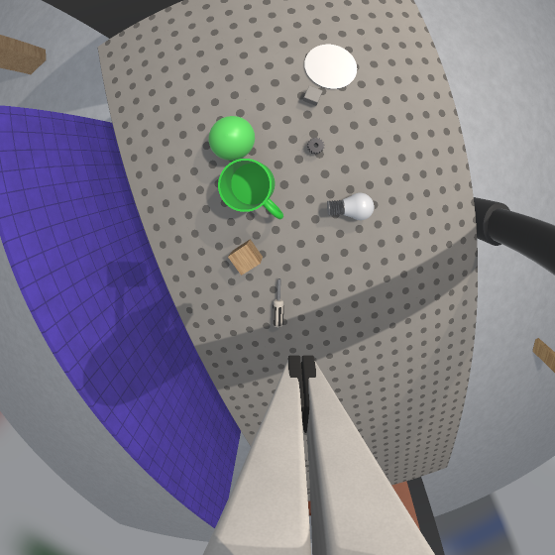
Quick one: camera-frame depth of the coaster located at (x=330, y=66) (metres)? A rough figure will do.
0.37 metres
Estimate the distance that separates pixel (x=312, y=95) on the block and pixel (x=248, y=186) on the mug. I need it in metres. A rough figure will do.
0.19 metres
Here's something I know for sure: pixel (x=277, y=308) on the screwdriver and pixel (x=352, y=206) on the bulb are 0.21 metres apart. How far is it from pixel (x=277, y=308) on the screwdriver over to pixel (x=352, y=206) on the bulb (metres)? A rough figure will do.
0.21 metres
